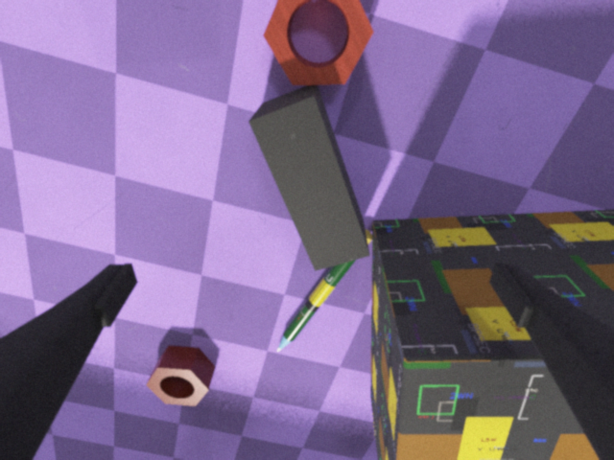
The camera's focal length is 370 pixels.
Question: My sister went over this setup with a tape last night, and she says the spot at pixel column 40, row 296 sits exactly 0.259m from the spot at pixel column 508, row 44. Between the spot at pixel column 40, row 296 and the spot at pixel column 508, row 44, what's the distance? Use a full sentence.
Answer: Taking depth into account, the spot at pixel column 40, row 296 and the spot at pixel column 508, row 44 are 0.259m apart.

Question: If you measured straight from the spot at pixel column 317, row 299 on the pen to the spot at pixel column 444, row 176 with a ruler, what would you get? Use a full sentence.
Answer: Taking depth into account, the spot at pixel column 317, row 299 on the pen and the spot at pixel column 444, row 176 are 0.086m apart.

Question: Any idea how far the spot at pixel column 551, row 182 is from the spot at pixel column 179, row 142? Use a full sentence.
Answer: The distance from the spot at pixel column 551, row 182 to the spot at pixel column 179, row 142 is 0.163m.

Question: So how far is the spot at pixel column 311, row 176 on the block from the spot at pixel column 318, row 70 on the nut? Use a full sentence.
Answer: The distance from the spot at pixel column 311, row 176 on the block to the spot at pixel column 318, row 70 on the nut is 0.037m.

